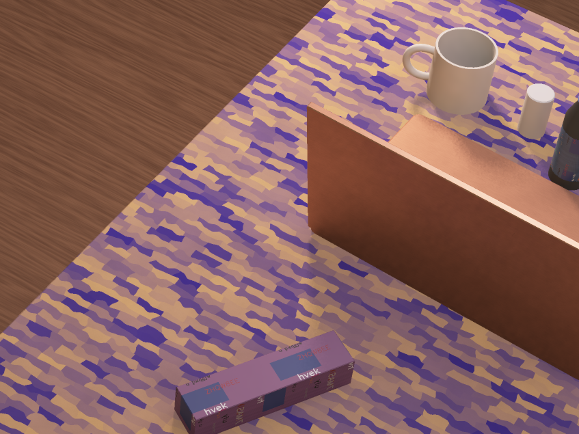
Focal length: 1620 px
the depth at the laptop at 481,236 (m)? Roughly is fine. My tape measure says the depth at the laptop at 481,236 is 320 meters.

Roughly 1.6 meters. The 320 meters figure must have the wrong number or unit.

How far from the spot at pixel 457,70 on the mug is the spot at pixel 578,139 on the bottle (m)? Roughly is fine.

0.2 meters.

